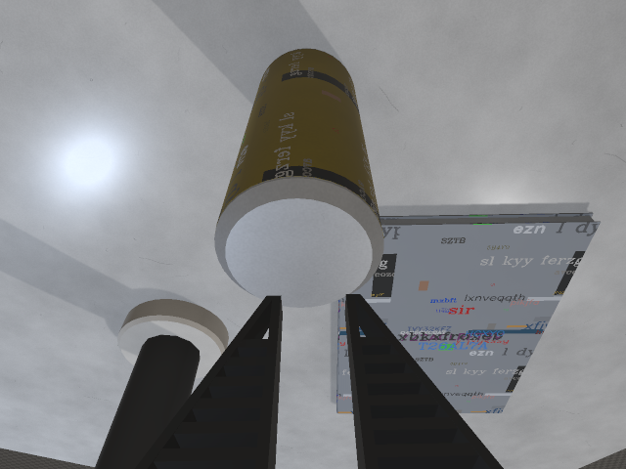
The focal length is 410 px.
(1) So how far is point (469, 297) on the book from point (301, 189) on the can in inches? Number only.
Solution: 10
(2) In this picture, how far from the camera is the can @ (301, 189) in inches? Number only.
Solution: 4
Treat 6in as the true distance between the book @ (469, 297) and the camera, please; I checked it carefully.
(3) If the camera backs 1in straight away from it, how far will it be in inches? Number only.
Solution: 7
